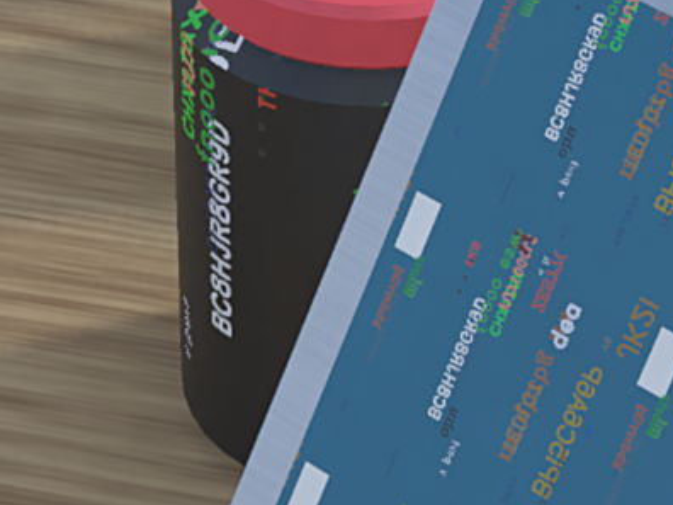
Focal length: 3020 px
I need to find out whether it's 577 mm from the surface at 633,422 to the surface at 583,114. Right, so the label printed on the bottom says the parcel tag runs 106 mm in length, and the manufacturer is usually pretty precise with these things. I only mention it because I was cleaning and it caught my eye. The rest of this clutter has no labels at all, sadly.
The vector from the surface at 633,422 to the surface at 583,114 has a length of 52 mm.
